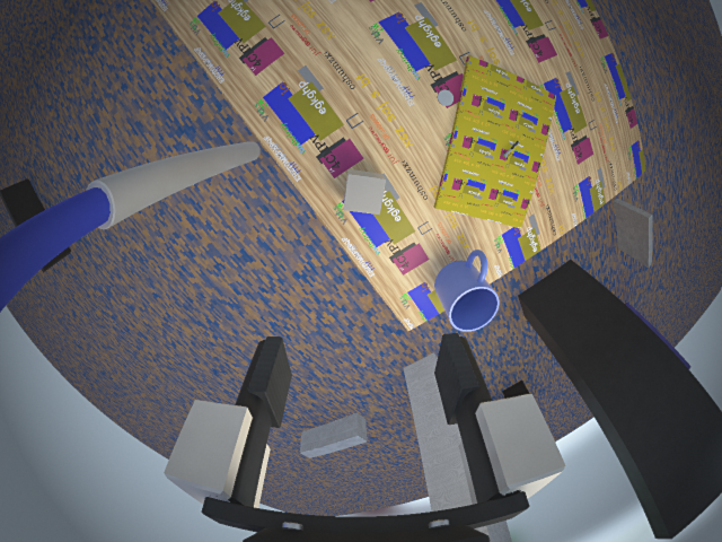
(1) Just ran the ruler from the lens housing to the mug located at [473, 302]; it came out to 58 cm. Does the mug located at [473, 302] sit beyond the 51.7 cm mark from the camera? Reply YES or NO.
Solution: YES.
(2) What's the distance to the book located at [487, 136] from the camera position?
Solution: About 43.5 cm.
